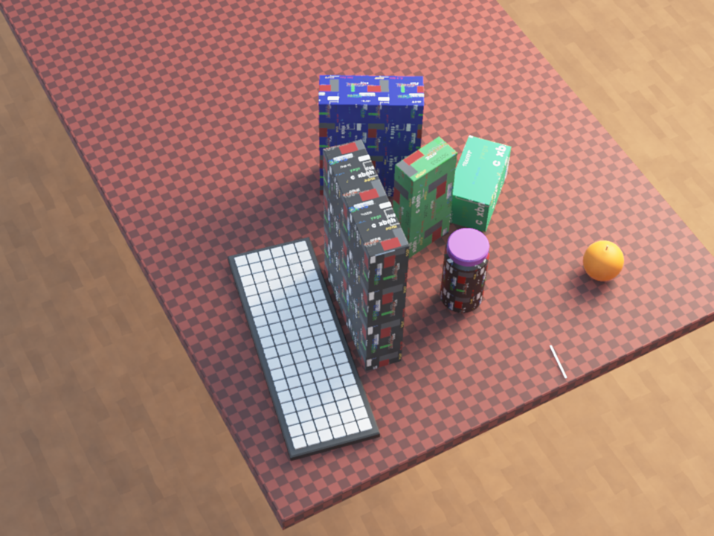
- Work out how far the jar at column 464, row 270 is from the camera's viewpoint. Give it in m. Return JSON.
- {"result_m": 1.92}
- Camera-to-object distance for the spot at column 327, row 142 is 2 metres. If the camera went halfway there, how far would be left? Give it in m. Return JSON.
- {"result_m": 1}
